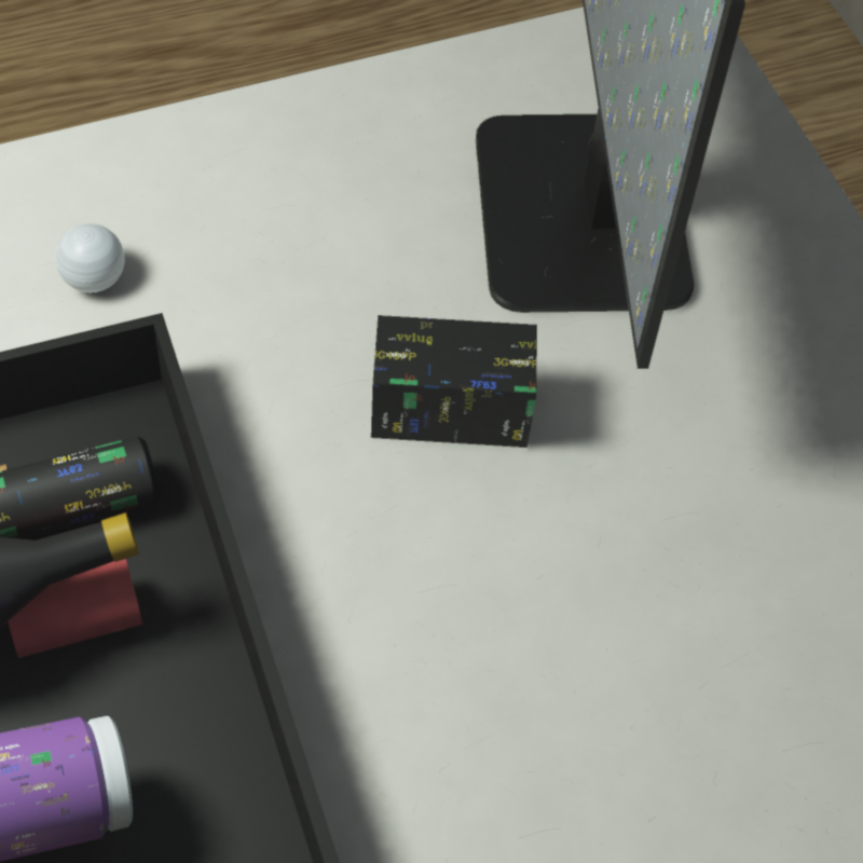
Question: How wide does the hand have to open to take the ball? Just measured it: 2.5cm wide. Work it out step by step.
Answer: True size = 2.5 cm (given)
There's nothing to calculate: the width is 2.5 cm.
